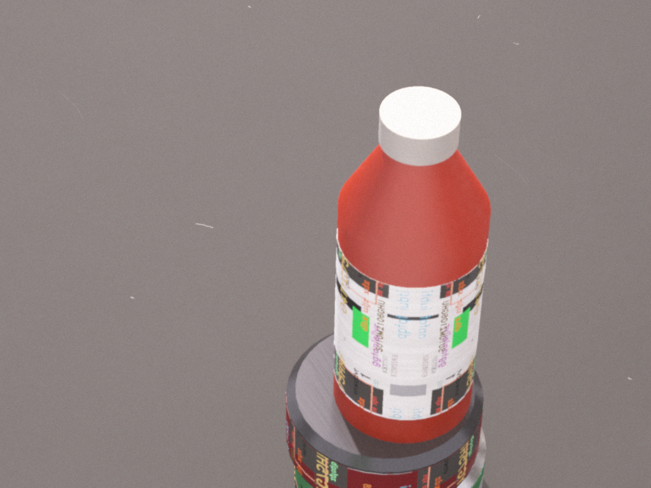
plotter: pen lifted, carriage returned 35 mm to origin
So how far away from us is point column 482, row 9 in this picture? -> Approx. 1082 mm.
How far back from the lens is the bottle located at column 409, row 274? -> Approx. 680 mm.
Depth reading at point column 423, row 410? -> Approx. 736 mm.
